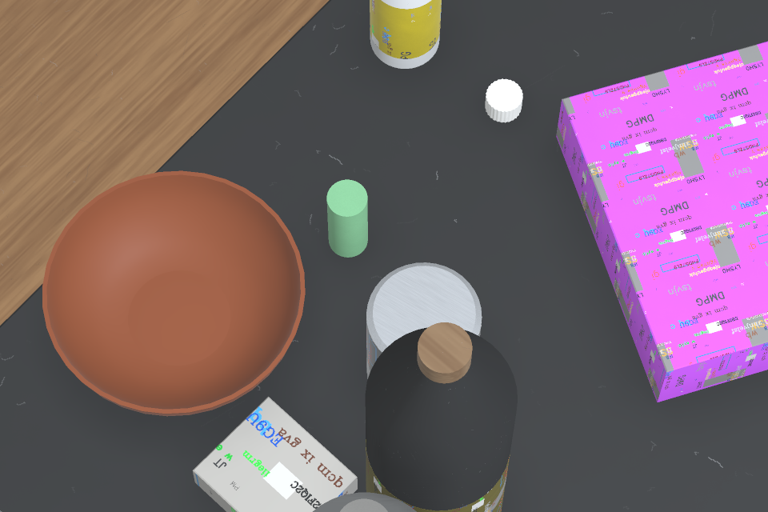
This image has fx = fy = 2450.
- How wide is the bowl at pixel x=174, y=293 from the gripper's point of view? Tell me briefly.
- I'd estimate 0.6 ft.
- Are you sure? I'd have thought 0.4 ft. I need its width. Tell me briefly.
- Something like 0.6 ft.
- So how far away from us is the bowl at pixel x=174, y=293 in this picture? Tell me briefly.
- Roughly 5.5 ft from the viewpoint.
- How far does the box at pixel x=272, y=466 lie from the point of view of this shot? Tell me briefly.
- That's 5.3 ft.
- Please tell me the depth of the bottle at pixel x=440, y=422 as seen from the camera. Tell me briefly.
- Looks like 4.5 ft.
